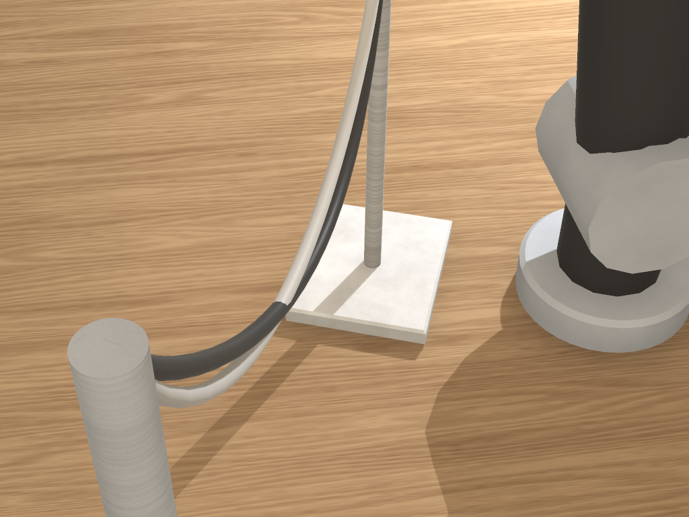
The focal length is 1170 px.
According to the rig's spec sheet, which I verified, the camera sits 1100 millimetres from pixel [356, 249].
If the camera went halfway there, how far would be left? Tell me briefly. Going by the figure you gave, it's 550 millimetres.
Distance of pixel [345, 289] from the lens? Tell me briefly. The depth is 1062 millimetres.
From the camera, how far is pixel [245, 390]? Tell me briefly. That's 999 millimetres.
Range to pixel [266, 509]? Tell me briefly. The depth is 912 millimetres.
